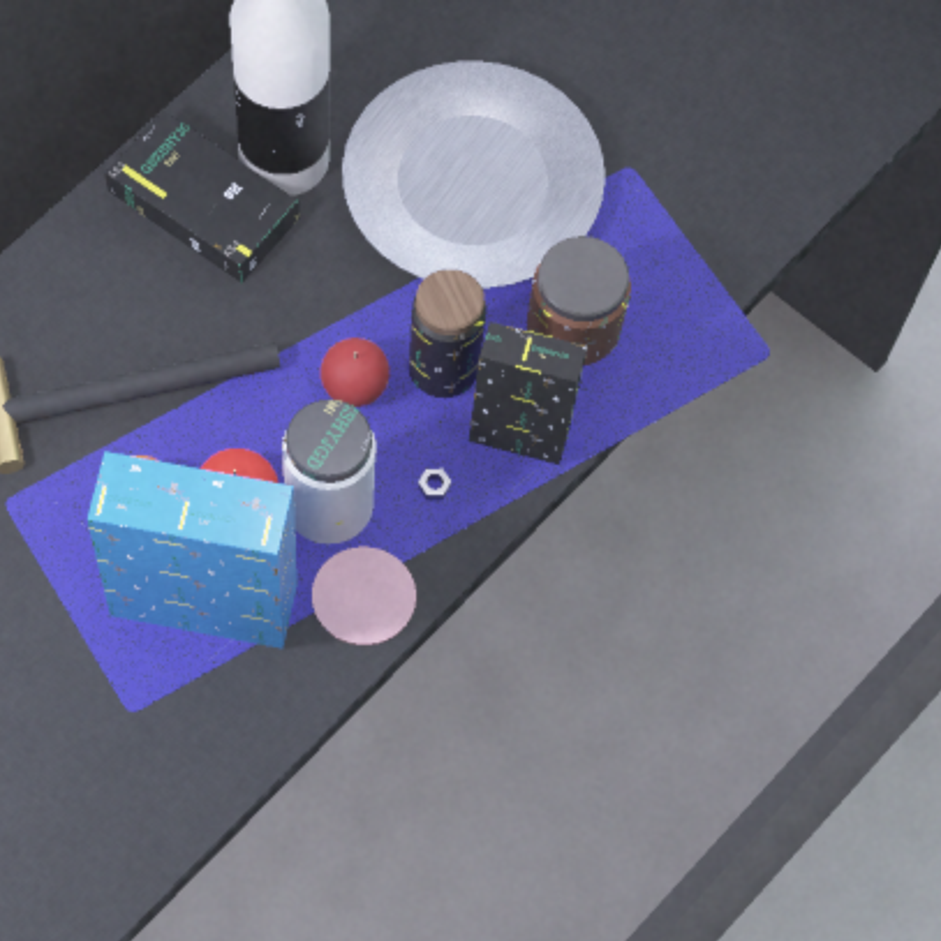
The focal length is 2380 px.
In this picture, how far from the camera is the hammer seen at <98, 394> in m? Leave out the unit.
2.2
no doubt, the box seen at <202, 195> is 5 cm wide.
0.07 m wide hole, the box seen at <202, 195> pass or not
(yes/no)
Yes.
